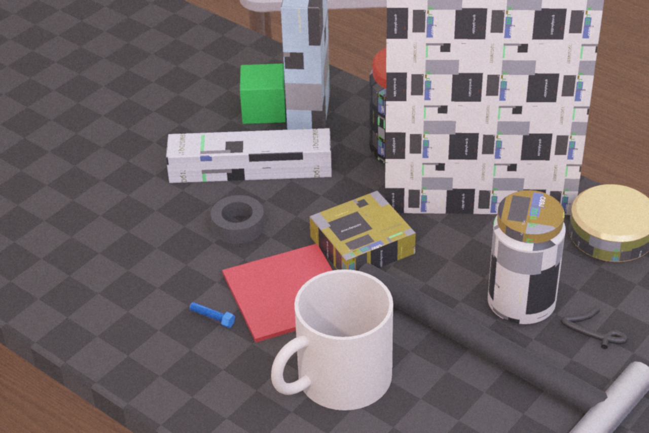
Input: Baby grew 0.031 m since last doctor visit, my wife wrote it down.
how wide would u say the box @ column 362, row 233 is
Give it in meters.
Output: 0.09
